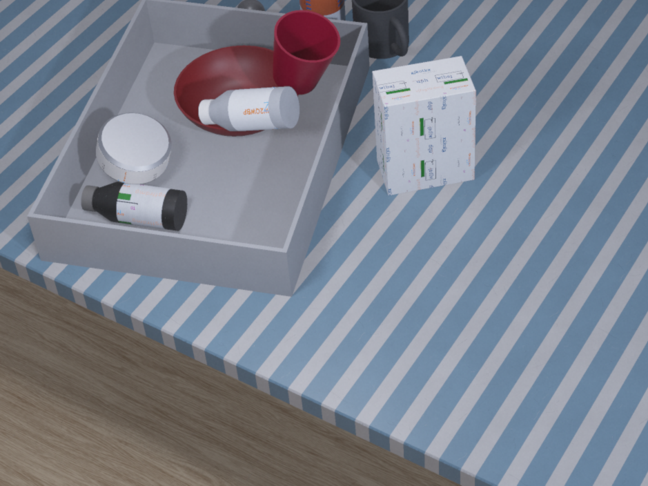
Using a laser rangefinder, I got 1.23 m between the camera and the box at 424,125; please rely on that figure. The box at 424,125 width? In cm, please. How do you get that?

Depth = 123.0 cm (from the question)
Edge pixels: (375, 134), (474, 117)
Apparent span = √((474 − 375)² + (134 − 117)²) = 100 px
Focal length ≈ 1430 px
Actual span = depth × apparent span / focal length = 123.0 × 100 / 1430 = 8.6 cm
